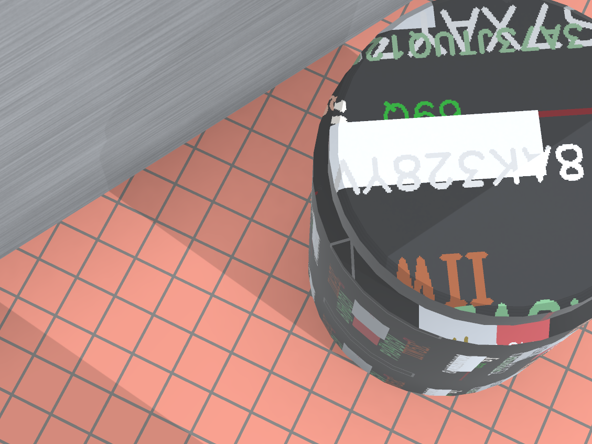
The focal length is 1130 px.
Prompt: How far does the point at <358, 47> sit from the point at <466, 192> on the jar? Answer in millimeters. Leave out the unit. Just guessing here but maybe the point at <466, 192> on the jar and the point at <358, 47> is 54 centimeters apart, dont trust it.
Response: 160

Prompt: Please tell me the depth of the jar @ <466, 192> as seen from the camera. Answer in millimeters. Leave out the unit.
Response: 266

